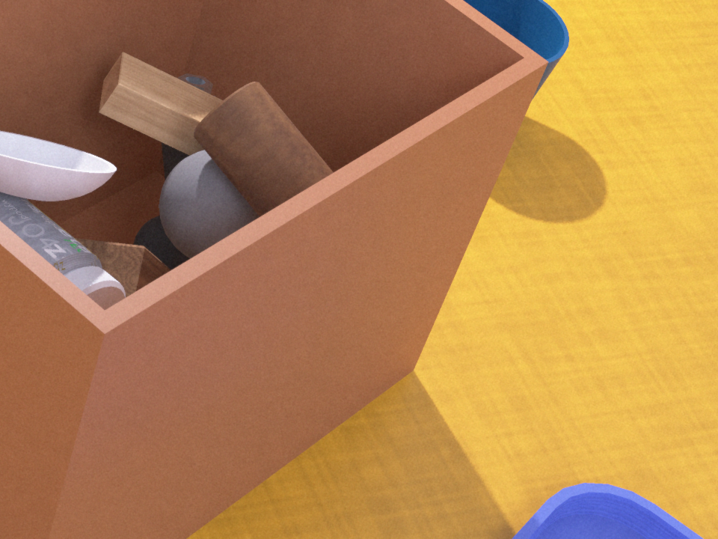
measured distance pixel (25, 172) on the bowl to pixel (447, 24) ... 22.7 cm
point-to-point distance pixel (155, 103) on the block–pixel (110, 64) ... 6.8 cm
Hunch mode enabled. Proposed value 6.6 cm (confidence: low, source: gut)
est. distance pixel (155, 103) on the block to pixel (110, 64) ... 6.8 cm
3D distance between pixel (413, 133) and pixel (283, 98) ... 19 cm
